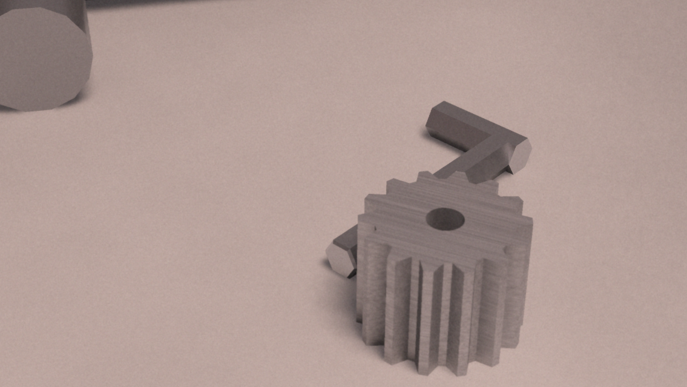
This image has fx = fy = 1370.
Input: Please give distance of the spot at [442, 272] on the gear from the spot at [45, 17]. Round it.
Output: ~5 inches
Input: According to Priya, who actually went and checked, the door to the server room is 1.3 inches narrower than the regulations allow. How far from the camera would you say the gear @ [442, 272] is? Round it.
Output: ~9 inches
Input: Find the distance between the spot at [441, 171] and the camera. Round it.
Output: ~11 inches
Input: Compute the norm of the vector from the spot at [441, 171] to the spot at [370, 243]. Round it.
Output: ~2 inches
